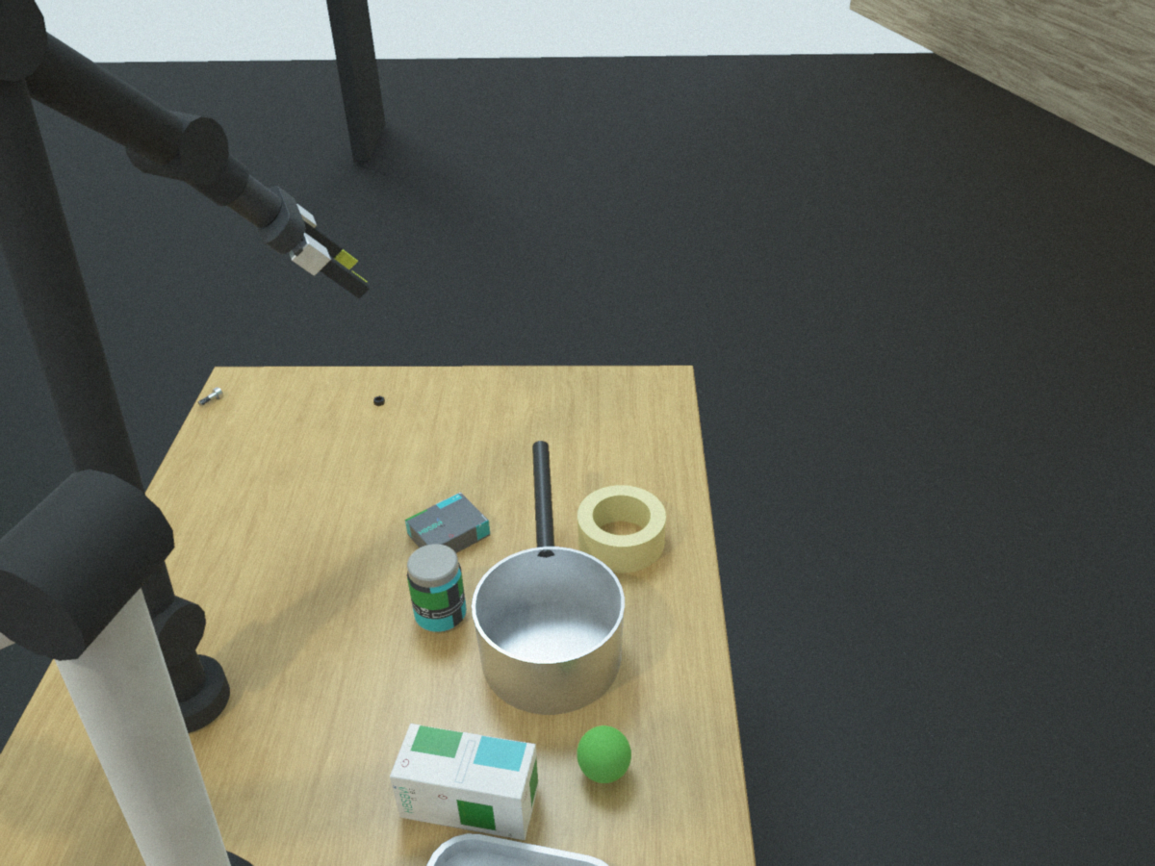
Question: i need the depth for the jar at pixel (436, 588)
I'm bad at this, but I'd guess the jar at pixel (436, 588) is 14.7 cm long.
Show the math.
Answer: True size ≈ 10.5 cm
Edges: (429, 544), (443, 630)
Apparent size = √((443 - 429)² + (630 - 544)²) = 87 px
Focal length ≈ 960 px
Distance = focal length · true size / apparent size = 960 · 10.5 / 87 = 115.9 cm
